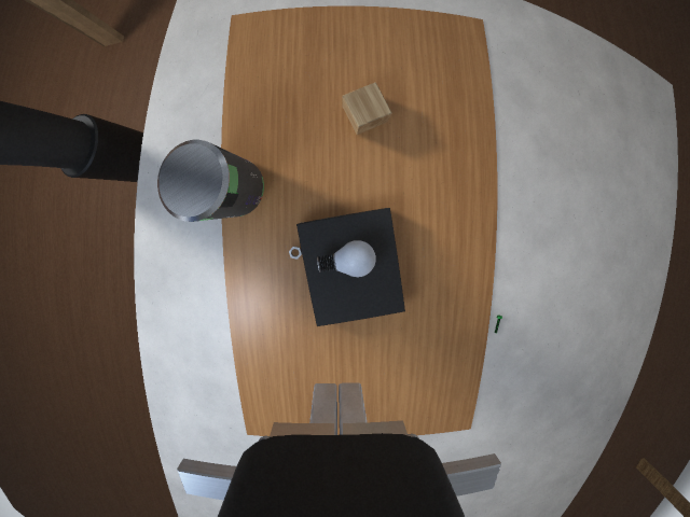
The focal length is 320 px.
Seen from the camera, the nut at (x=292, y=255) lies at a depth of 14 inches.
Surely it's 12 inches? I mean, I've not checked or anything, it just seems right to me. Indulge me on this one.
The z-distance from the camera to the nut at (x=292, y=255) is 14 inches.
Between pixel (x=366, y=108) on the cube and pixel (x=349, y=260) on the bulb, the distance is 6 inches.
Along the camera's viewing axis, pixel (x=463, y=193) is 14 inches out.
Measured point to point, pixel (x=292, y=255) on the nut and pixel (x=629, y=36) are 93 inches apart.
